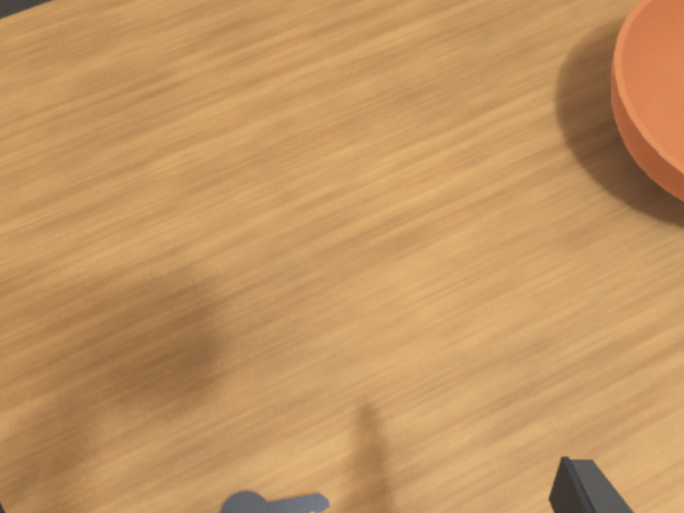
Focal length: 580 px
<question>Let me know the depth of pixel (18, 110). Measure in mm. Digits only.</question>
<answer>292</answer>
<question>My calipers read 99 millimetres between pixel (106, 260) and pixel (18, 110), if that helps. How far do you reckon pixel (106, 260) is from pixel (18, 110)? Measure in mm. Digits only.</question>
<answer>99</answer>
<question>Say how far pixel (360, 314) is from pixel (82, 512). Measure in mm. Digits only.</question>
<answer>134</answer>
